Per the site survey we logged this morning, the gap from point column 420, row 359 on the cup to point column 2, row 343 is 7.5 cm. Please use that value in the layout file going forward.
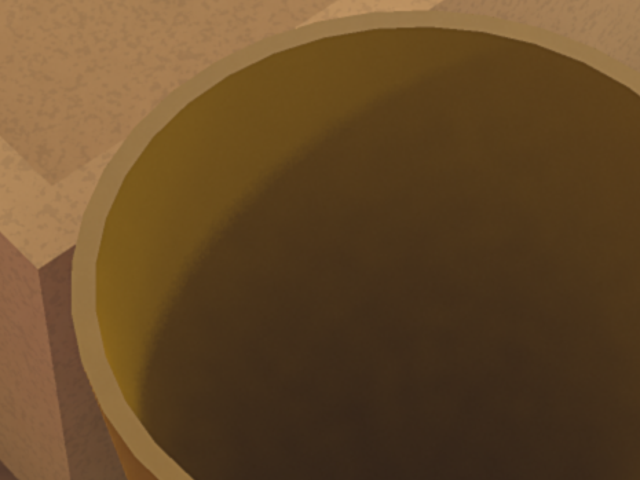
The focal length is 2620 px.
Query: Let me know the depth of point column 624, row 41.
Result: That's 51.9 cm.
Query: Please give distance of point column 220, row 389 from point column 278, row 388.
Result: It comes to 1.7 cm.
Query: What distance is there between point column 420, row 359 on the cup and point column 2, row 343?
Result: I get 7.5 cm.
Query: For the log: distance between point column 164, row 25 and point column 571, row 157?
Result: It comes to 16.5 cm.
